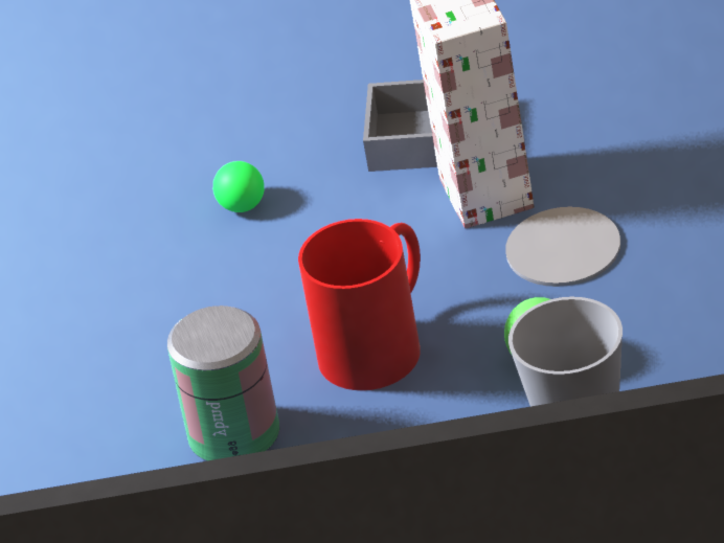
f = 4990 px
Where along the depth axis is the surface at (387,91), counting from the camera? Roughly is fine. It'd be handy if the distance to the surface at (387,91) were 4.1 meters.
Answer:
Approx. 4.2 meters
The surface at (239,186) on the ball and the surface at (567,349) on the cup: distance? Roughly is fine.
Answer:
Approx. 0.4 meters
